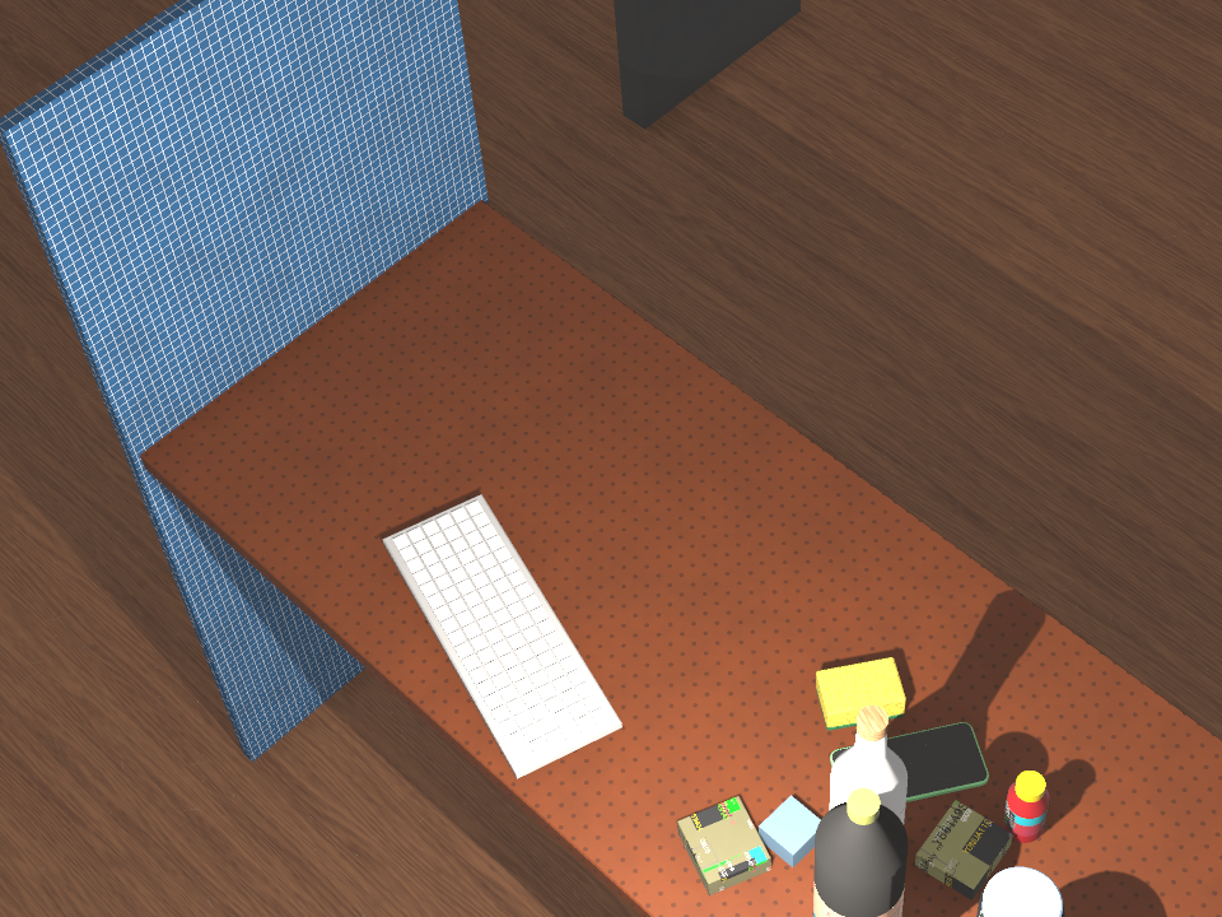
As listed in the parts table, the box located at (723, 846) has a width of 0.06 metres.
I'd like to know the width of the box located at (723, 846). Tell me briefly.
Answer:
No need to estimate: it's 0.06 metres.
